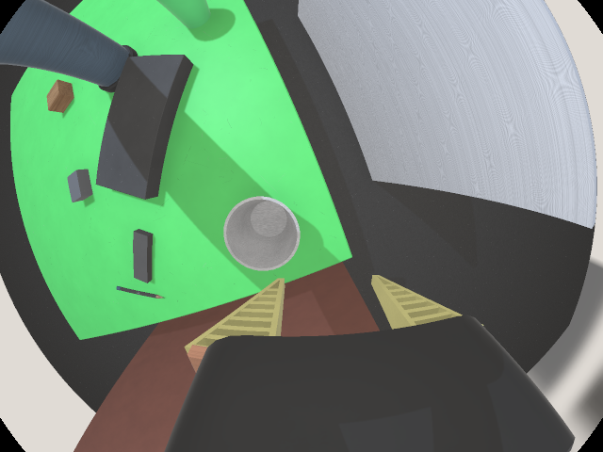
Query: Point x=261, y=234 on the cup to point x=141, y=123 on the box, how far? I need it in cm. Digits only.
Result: 24
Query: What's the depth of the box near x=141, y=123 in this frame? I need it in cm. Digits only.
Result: 23
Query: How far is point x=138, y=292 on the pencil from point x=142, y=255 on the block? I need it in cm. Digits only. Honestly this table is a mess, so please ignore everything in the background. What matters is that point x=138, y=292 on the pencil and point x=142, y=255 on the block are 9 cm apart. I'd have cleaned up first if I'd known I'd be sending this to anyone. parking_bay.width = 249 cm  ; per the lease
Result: 9
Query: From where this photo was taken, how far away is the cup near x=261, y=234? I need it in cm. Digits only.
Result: 31
